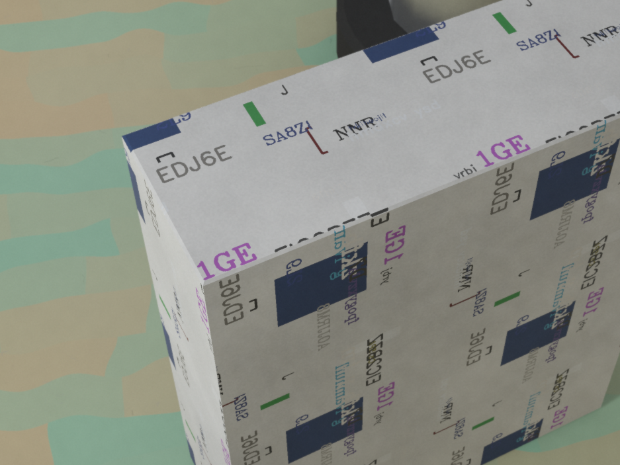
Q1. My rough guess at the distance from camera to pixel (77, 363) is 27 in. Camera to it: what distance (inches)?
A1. 20.9

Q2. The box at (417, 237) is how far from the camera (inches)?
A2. 13.4

